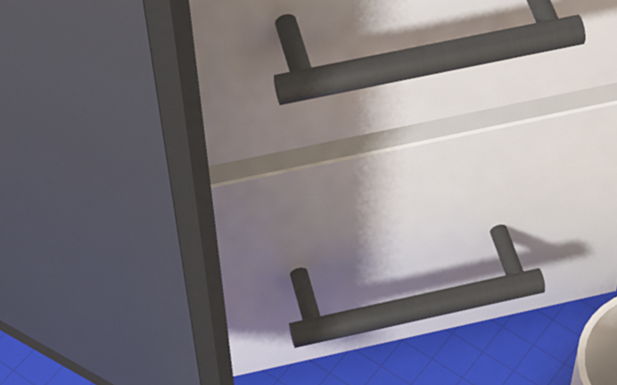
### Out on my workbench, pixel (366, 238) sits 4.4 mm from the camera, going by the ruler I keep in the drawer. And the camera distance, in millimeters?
Roughly 730 mm. The 4.4 mm figure must have the wrong number or unit.

